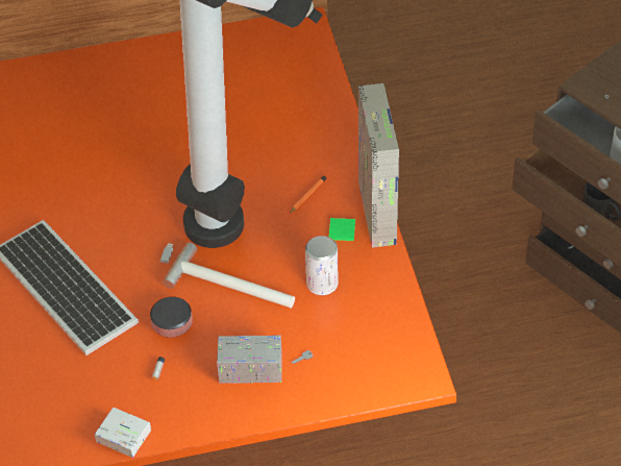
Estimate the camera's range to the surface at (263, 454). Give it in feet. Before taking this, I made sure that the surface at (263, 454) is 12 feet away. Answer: 12 feet, as you mentioned.
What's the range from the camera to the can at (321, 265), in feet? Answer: The camera is 9.6 feet from the can at (321, 265).
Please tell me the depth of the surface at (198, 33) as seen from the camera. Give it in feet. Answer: Depth: 8.9 feet.
